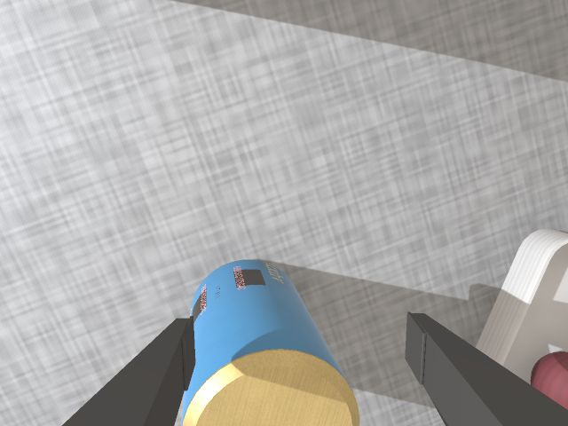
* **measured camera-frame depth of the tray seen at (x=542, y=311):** 31cm
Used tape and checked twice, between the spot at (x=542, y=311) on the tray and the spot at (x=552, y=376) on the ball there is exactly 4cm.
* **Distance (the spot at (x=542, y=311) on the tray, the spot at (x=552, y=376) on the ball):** 4cm
